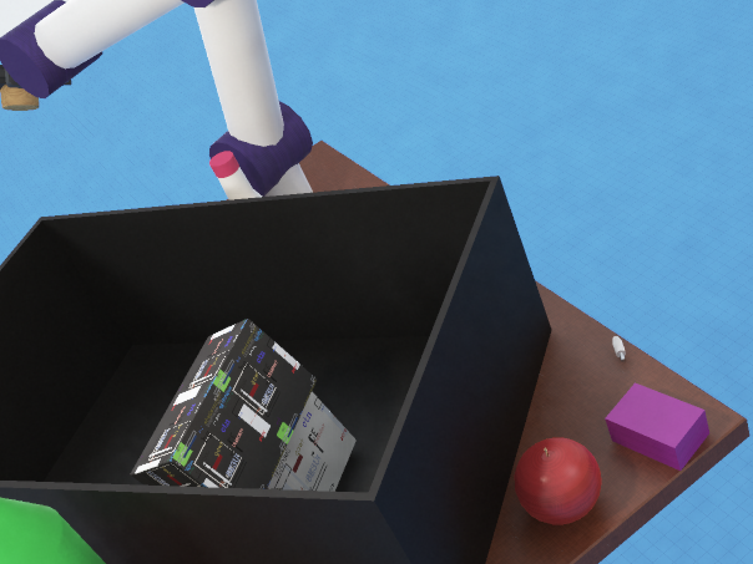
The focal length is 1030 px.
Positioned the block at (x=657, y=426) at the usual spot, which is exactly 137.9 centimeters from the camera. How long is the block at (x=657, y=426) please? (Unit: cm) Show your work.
Depth = 137.9 cm (from the question)
Opposite edges: (614, 406), (701, 444)
Span in the image = sqrt((701 - 614)^2 + (444 - 406)^2) = 95 px
Actual span = depth * span in the image / focal length = 137.9 * 95 / 1030 = 12.7 cm
